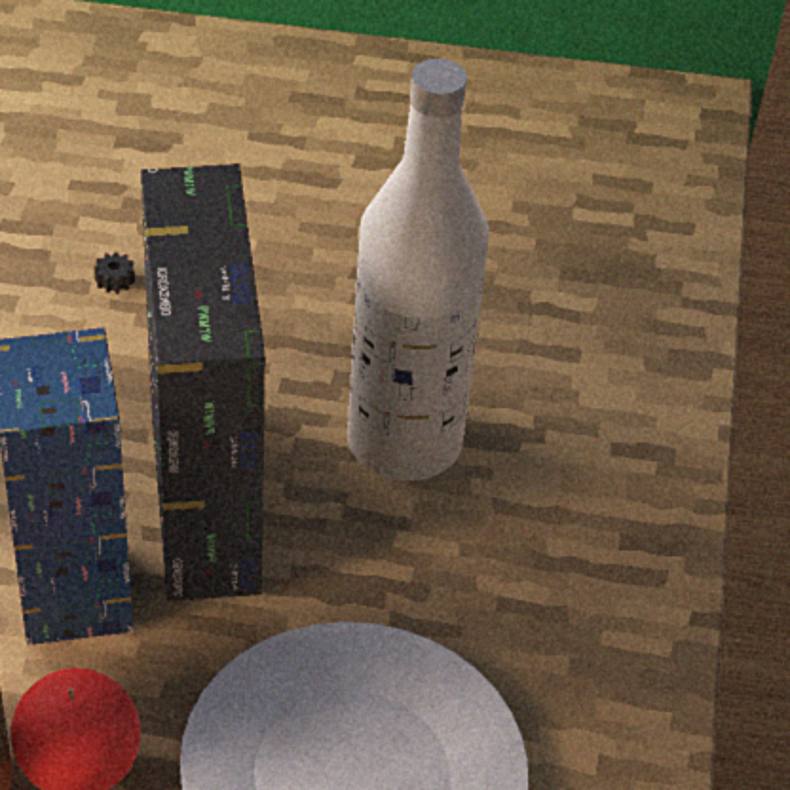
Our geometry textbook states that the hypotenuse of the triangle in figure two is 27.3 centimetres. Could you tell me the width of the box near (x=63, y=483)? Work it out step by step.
Depth: about 115.4 cm
Opposite edges: (7, 492), (122, 479)
Apparent size = sqrt((122 - 7)^2 + (492 - 479)^2) = 116 px
Focal length: about 2080 px
Real size = depth * apparent size / focal length = 115.4 * 116 / 2080 = 6.4 cm
